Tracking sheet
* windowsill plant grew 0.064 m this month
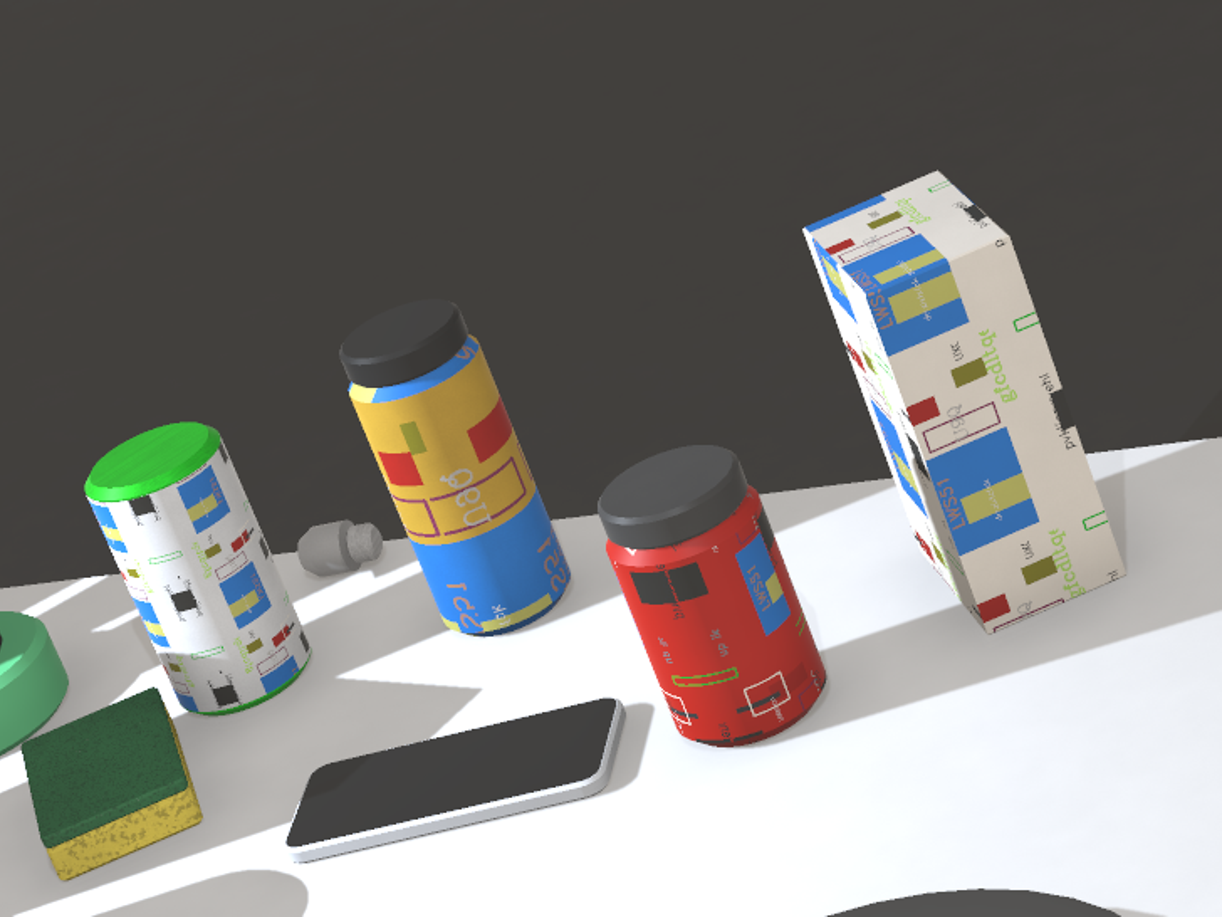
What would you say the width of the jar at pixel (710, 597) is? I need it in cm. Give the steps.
Distance from the camera: about 167.1 cm
Endpoints: (636, 625), (787, 567)
Size in pixels = sqrt((787 - 636)^2 + (625 - 567)^2) = 162 px
Focal length: about 4140 px
Real size = distance from the camera * size in pixels / focal length = 167.1 * 162 / 4140 = 6.5 cm
